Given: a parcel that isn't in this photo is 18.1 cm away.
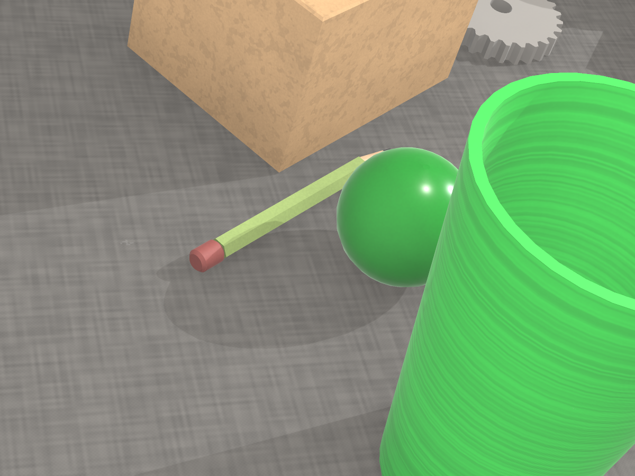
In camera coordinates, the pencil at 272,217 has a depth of 38.3 cm.
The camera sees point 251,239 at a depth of 37.7 cm.
